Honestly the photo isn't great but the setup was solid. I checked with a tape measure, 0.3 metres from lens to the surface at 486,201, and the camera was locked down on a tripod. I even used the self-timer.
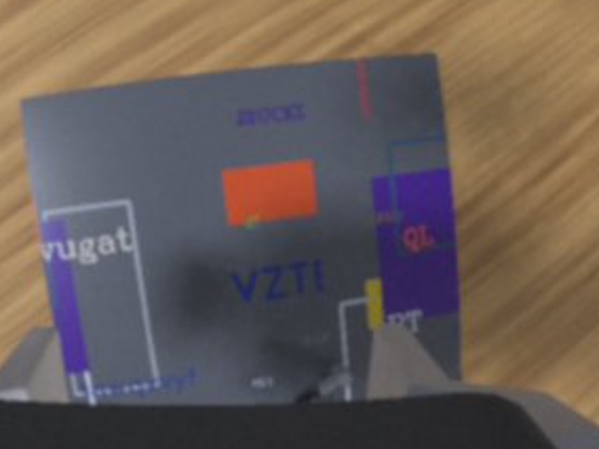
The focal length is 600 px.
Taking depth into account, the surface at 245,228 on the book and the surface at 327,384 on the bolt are 0.08 metres apart.
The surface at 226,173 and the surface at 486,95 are 0.14 metres apart.
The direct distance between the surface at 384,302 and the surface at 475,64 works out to 0.13 metres.
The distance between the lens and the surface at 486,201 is 0.3 metres.
